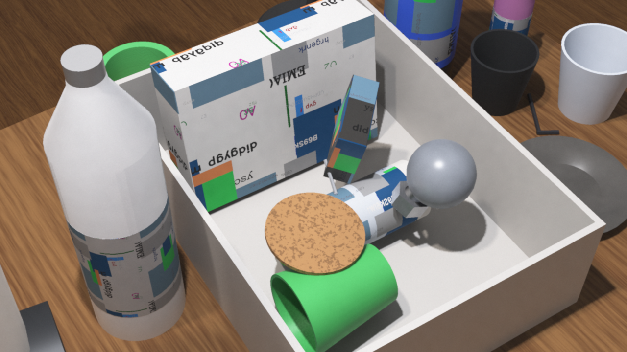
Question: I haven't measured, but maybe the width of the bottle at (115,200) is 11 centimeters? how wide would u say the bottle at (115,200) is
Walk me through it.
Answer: Depth ≈ 74.5 cm
Endpoints: (62, 207), (164, 176)
Apparent size = √((164 - 62)² + (207 - 176)²) = 107 px
Focal length ≈ 920 px
Physical size = depth · apparent size / focal length = 74.5 · 107 / 920 = 8.7 cm
